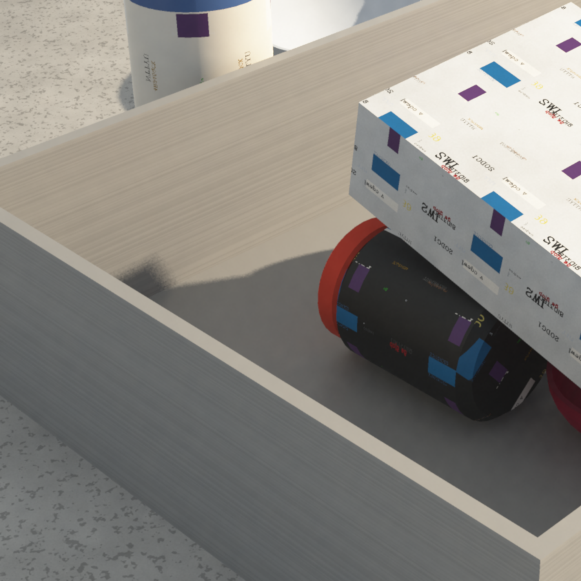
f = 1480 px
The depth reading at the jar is 29.3 inches.
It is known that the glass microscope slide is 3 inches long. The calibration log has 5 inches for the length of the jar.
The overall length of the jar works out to 5 inches.
